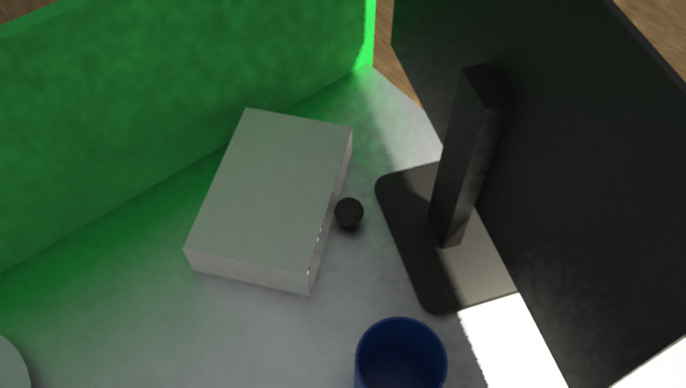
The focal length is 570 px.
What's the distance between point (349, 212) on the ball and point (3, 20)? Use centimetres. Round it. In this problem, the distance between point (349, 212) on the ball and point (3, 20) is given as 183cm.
183
